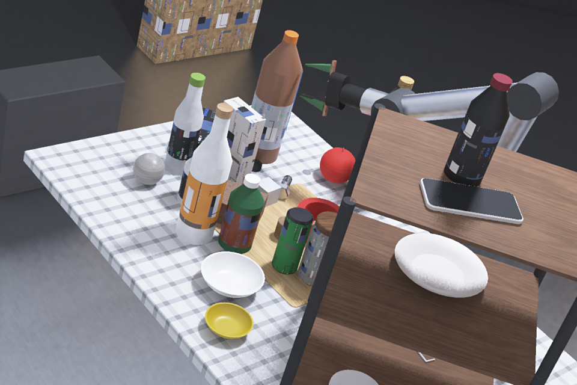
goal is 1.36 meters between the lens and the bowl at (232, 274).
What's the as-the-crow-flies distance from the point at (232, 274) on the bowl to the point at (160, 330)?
1.05 meters
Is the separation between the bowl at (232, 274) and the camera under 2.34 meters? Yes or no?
yes
